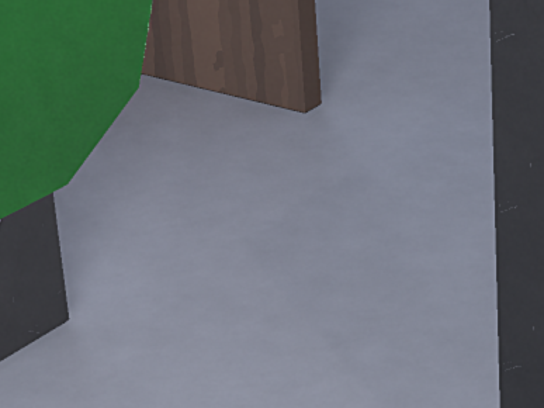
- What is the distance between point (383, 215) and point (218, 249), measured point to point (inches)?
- 9 in
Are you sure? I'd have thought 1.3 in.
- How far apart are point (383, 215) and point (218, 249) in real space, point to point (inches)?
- 9 in
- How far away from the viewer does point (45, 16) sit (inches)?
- 15 in
